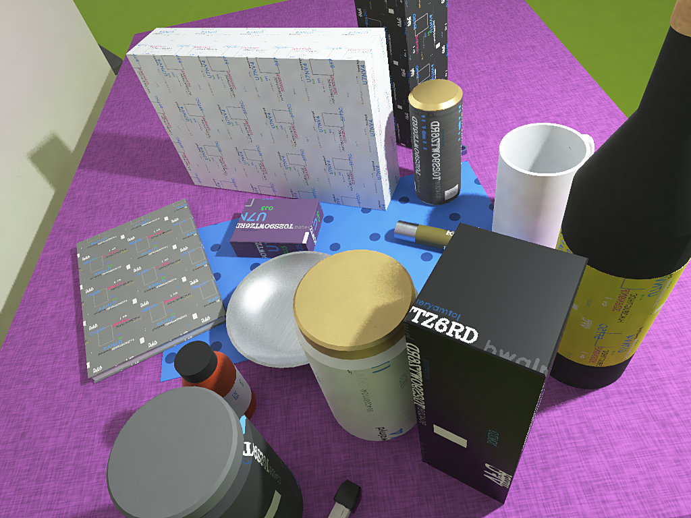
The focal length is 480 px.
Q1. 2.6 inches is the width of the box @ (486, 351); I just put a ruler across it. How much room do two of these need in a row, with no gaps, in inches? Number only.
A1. 5.2

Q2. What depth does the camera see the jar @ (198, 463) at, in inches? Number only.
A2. 10.1

